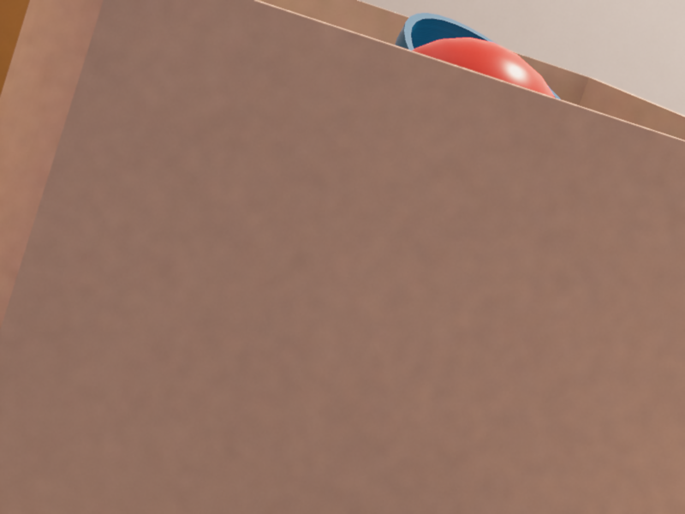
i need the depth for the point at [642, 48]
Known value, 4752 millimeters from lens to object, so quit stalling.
4752 millimeters
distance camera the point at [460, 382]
777 millimeters
